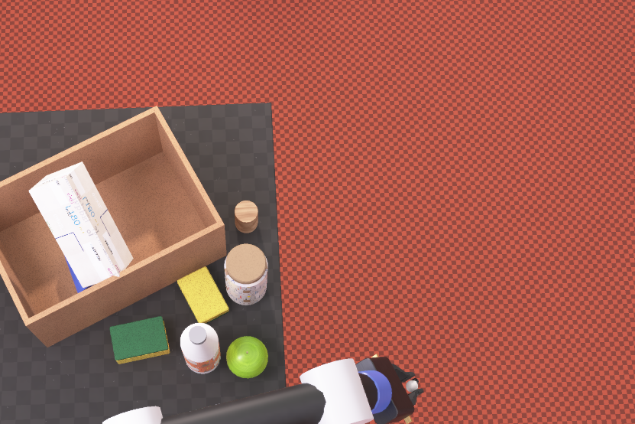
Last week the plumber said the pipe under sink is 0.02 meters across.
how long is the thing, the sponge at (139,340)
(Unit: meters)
0.1 meters
